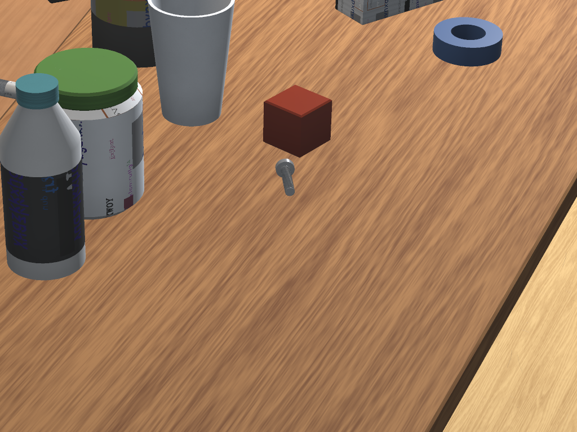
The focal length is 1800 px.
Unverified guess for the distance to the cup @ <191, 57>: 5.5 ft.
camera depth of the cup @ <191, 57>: 4.9 ft
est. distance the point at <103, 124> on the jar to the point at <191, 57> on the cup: 0.5 ft
